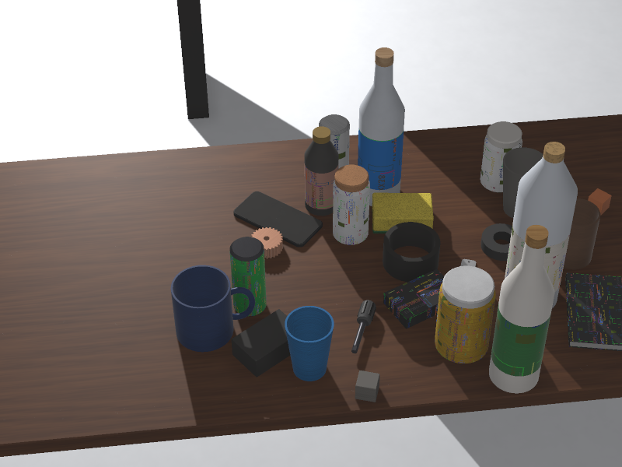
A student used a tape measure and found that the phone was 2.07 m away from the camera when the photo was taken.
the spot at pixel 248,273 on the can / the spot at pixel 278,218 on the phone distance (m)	0.23
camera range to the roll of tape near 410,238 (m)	2.02
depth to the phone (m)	2.07
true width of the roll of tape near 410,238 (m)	0.09
